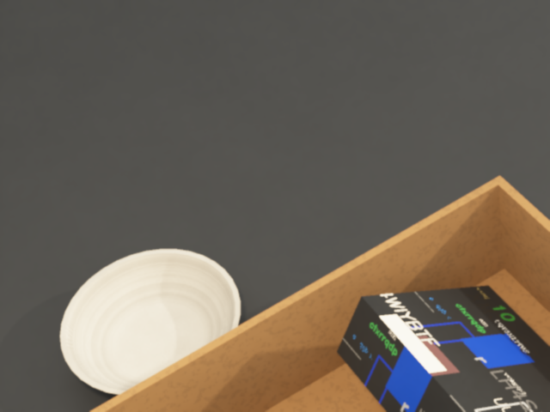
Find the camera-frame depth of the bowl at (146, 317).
32.3 inches

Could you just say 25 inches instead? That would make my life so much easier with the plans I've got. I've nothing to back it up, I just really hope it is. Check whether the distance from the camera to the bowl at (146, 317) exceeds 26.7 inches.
yes

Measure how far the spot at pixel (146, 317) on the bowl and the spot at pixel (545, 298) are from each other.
9.3 inches

